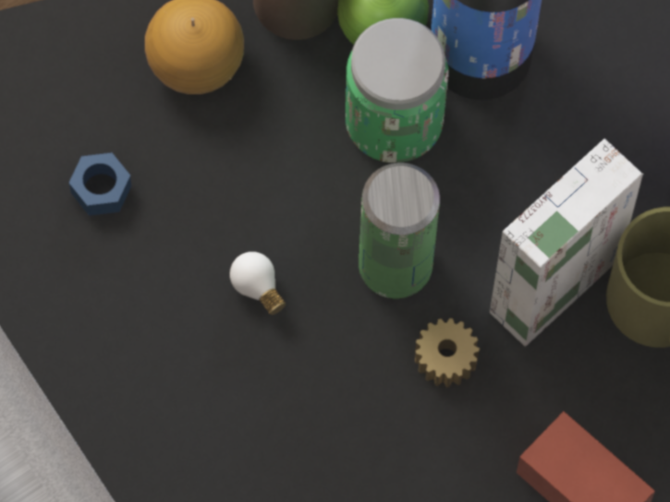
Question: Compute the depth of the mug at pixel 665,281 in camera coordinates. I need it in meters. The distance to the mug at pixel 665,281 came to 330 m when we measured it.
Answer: About 2.31 m, going by the photo. Is 330 m a typo?

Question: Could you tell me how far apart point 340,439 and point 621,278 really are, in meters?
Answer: 0.23 m

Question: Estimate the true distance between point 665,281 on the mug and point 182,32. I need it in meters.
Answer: 0.39 m

